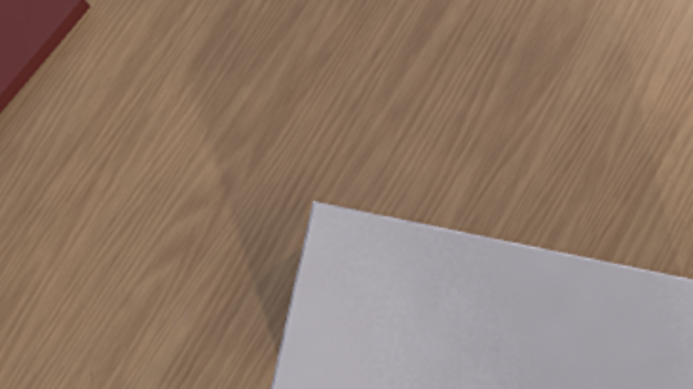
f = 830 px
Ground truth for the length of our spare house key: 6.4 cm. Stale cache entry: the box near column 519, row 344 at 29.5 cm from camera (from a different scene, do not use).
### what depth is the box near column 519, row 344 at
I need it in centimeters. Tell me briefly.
The box near column 519, row 344 sits 24.4 cm from the camera.

